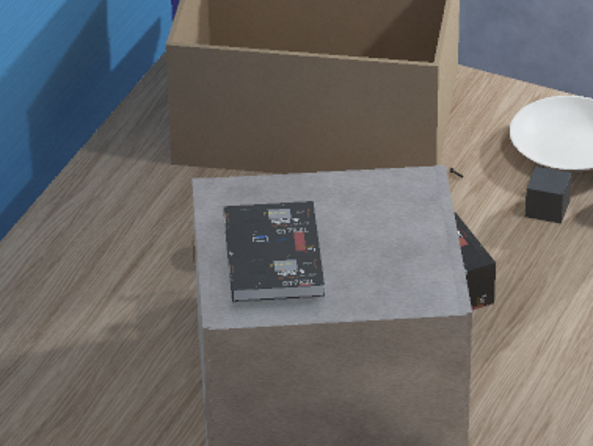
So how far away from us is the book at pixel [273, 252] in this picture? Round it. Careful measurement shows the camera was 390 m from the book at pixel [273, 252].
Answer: Roughly 386 cm. The 390 m figure must have the wrong number or unit.
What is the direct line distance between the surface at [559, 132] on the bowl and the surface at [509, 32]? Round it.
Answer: 53 cm
